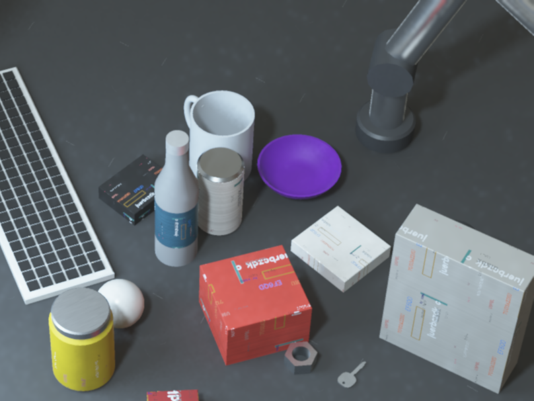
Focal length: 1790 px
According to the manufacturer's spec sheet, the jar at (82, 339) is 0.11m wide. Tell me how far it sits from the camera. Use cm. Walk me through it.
Actual size = 11.0 cm (from the question)
Edges: (51, 340), (113, 338)
Size in the image = √((113 − 51)² + (340 − 338)²) = 62 px
Distance = focal length × actual size ÷ size in the image = 1790 × 11.0 ÷ 62 = 317.6 cm
